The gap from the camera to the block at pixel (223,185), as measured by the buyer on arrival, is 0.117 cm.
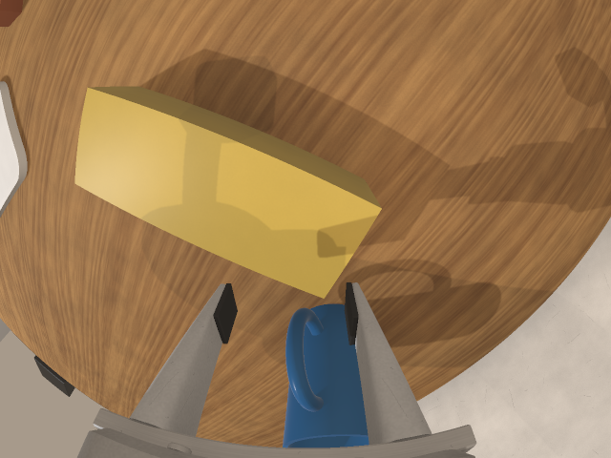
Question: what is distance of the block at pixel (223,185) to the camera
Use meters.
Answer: I think there's been a mix-up: it looks like 0.117 m, not 0.117 cm.

